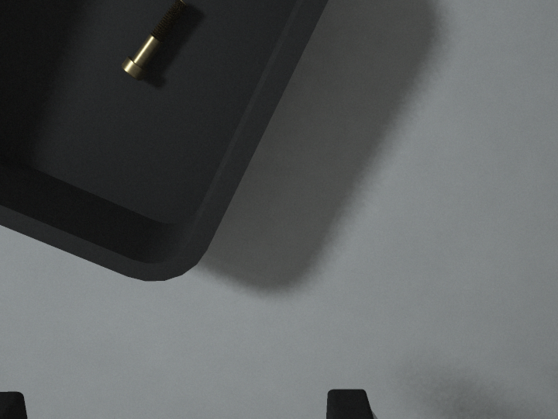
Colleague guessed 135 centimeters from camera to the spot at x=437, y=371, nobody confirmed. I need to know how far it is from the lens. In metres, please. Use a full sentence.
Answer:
Relative to the camera, the spot at x=437, y=371 sits at a depth of 0.261 m.
